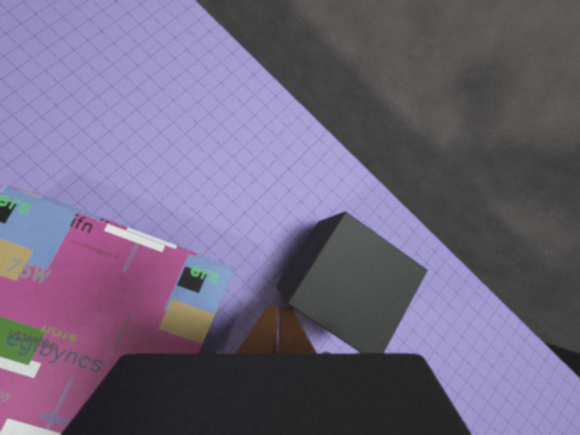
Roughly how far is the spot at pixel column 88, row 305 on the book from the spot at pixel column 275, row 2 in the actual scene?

0.616 m.

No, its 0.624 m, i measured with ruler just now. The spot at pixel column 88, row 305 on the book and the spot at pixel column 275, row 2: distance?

0.624 m.

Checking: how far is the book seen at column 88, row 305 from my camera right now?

0.129 m.

